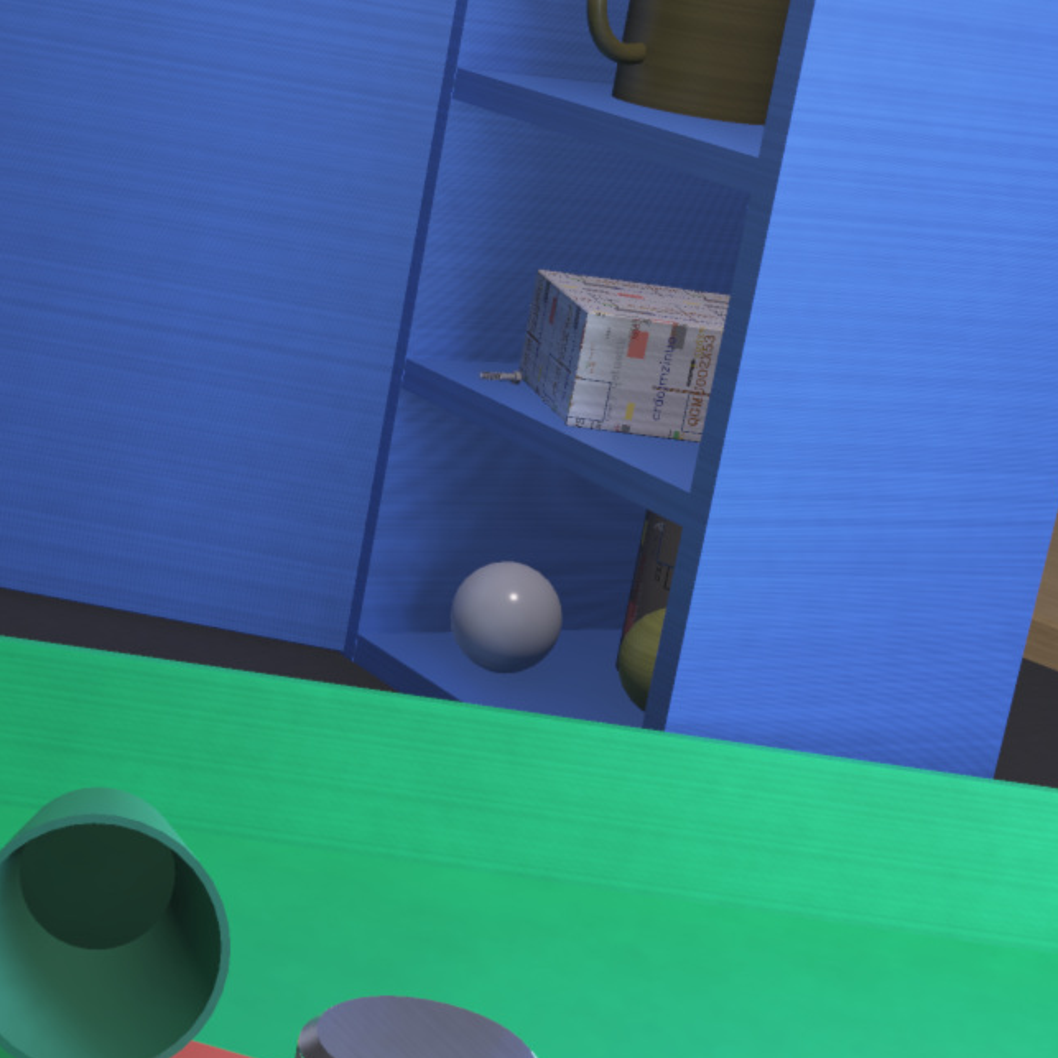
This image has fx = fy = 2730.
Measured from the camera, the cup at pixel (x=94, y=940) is 39 inches away.
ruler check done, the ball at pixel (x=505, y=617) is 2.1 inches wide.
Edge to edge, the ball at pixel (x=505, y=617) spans 2.1 inches.
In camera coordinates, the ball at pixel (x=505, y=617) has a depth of 52.7 inches.
